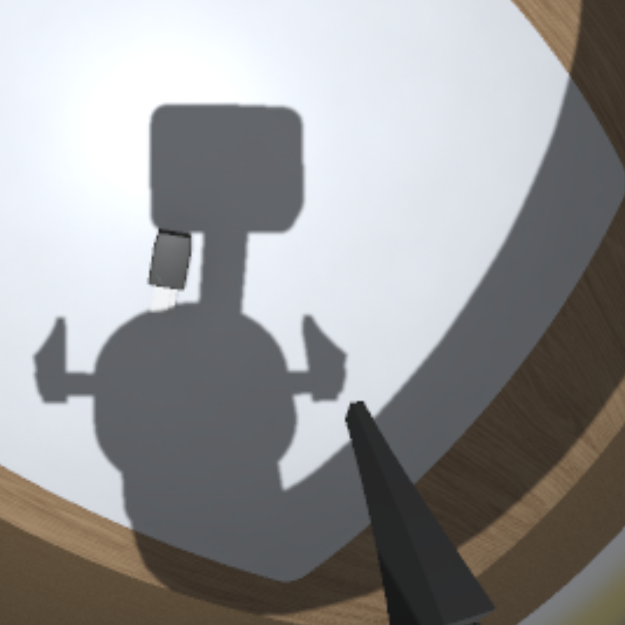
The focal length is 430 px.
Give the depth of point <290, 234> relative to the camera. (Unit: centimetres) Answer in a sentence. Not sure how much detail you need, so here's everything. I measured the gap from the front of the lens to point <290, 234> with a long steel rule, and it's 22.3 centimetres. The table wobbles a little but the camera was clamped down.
That's 22.3 centimetres.
